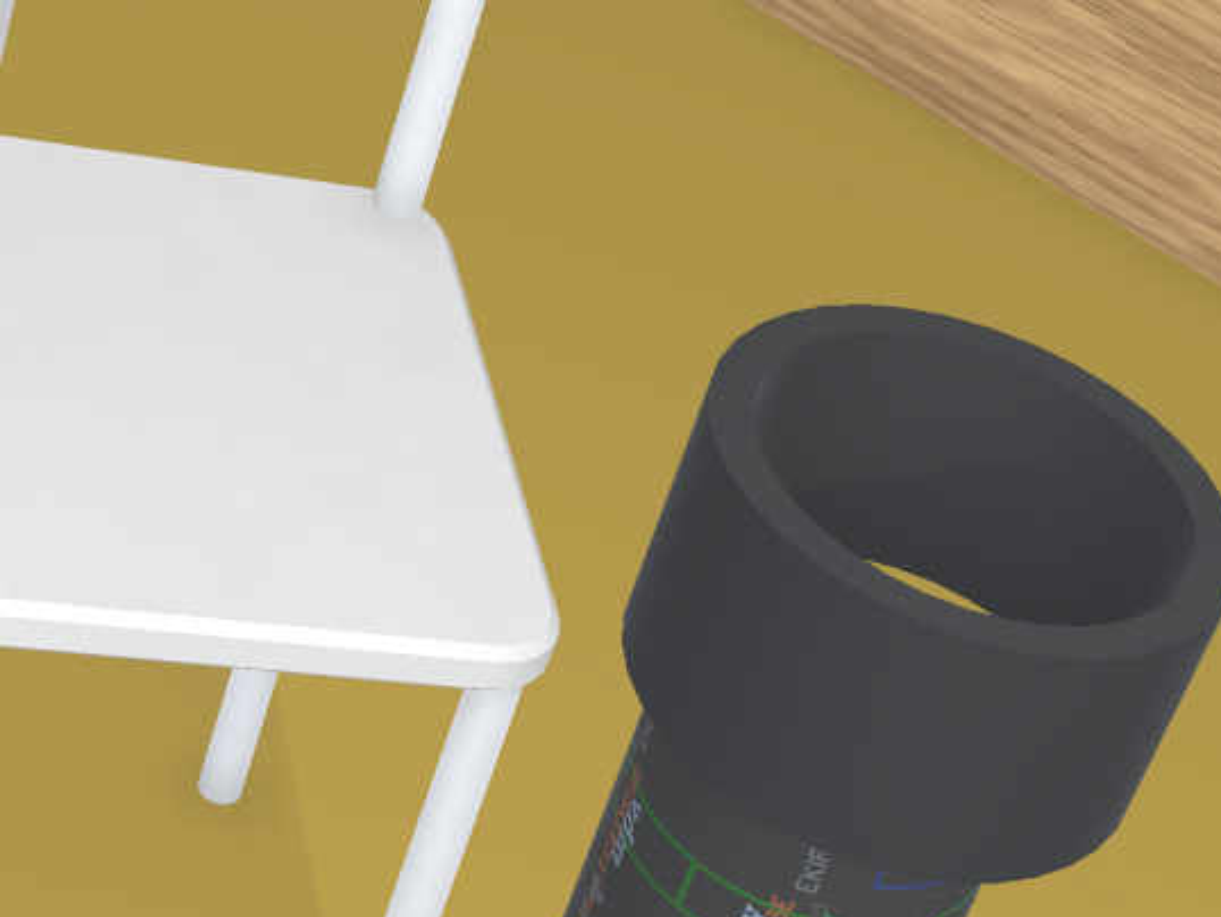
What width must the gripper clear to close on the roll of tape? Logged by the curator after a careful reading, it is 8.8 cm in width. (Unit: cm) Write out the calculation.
Real size: about 8.8 cm (your figure)
So the width is 8.8 cm.
